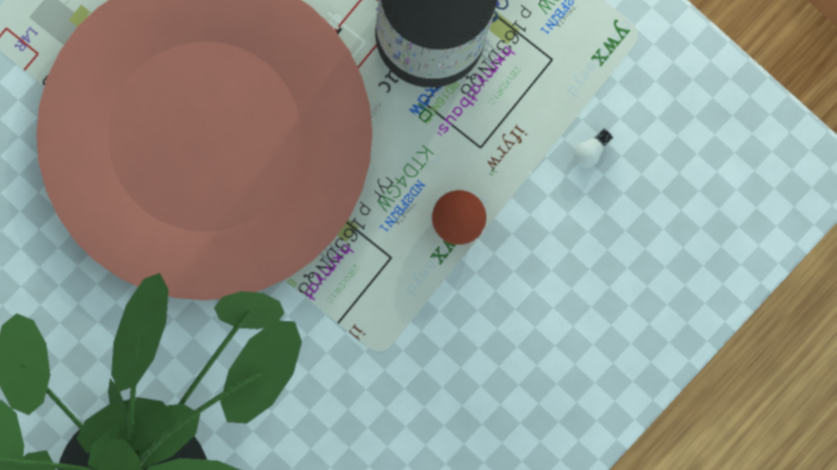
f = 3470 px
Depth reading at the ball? Depth: 2.68 metres.
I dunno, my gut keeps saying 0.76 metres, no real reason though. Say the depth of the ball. Depth: 2.68 metres.
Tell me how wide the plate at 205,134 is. That'd be about 0.26 metres.
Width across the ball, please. Probably around 0.04 metres.
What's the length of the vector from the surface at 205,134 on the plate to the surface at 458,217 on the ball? Roughly 0.21 metres in a straight line.
